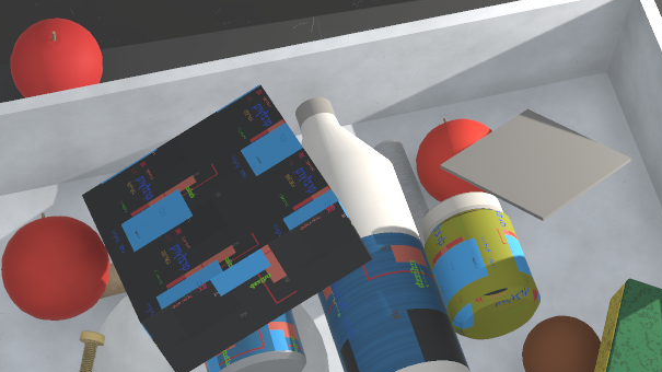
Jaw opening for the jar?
around 0.07 meters
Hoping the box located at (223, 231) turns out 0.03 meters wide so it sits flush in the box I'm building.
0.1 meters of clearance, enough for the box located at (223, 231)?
no
